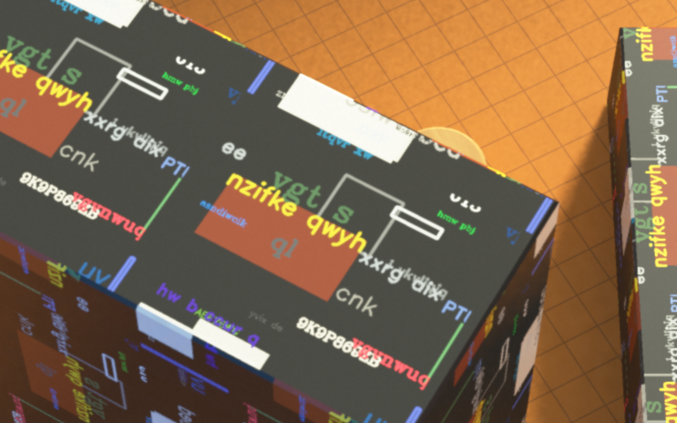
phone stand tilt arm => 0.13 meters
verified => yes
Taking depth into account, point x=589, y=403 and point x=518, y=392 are 0.16 meters apart.
